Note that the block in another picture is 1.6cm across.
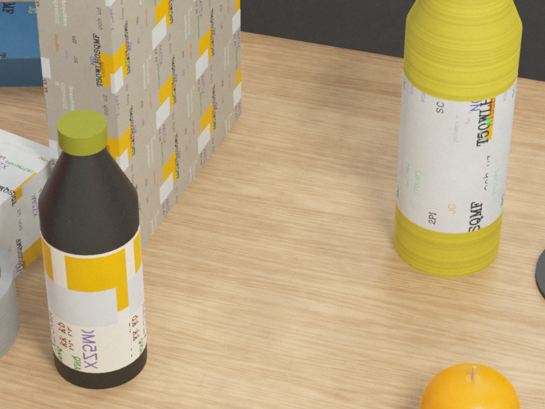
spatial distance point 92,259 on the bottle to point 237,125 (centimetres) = 33
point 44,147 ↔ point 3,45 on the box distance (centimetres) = 21
